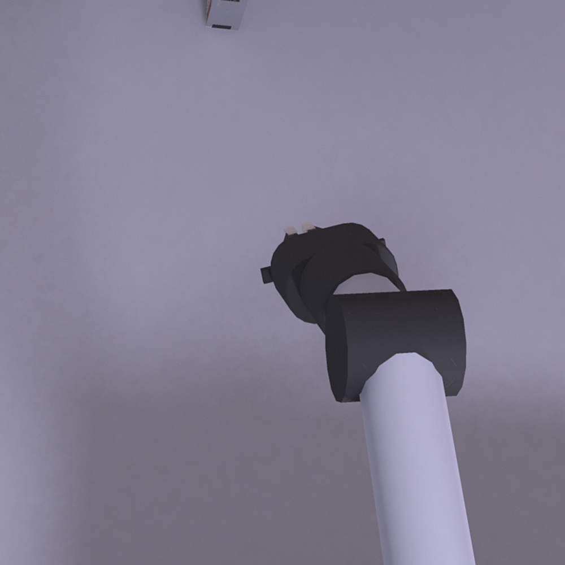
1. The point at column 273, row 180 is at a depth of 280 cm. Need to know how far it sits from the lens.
280 cm
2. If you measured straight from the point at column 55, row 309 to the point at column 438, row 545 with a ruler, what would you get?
approximately 173.7 cm
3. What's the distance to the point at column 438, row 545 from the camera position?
approximately 101.9 cm
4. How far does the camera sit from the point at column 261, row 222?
approximately 277.7 cm
